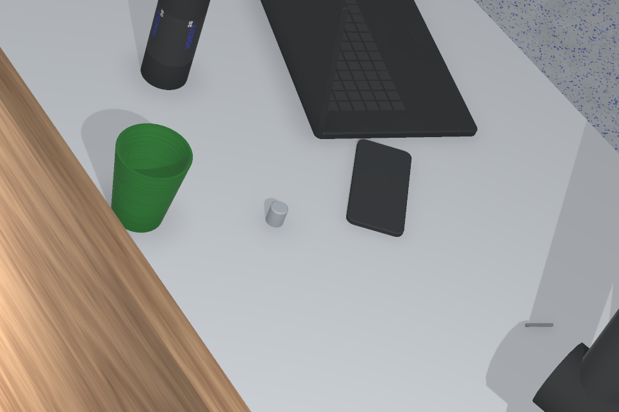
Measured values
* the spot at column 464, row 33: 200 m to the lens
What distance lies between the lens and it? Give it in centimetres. About 201 centimetres, going by the photo. Is 200 m a typo?
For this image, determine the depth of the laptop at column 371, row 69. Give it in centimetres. About 187 centimetres.
